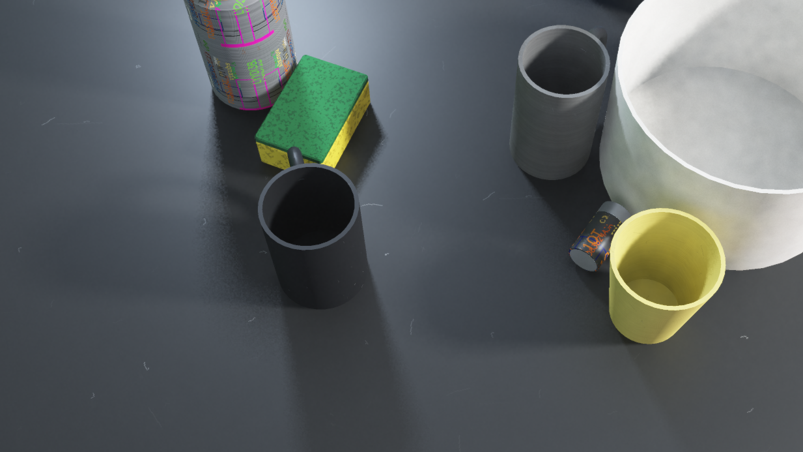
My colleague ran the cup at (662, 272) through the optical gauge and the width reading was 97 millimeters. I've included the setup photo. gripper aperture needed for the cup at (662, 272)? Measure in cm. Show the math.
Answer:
Physical span ≈ 9.7 cm (as stated)
Answer: 9.7 cm
